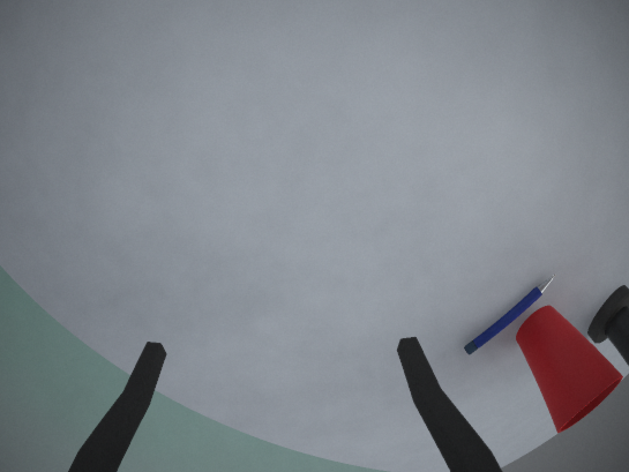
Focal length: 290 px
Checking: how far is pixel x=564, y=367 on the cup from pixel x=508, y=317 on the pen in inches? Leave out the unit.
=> 2.8
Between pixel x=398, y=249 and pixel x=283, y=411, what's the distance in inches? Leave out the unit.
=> 8
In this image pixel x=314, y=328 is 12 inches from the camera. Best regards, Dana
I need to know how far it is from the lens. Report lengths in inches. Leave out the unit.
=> 12
